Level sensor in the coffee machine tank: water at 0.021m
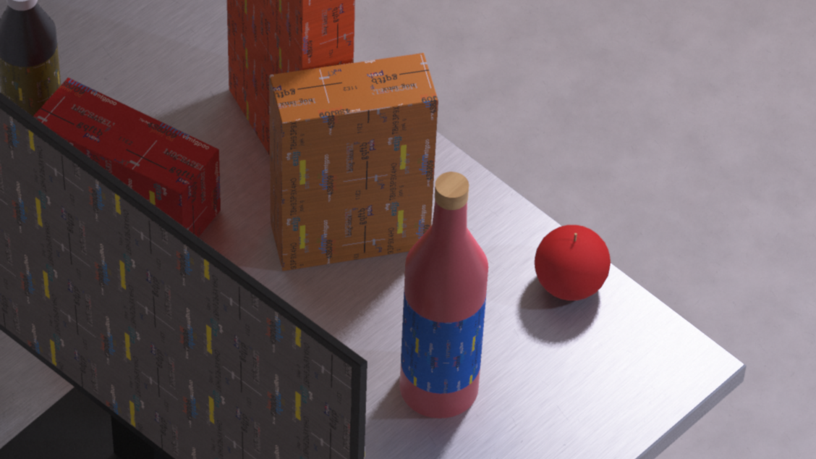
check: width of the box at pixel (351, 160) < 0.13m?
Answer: no
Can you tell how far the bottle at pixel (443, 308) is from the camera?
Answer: Roughly 2.79m from the viewpoint.
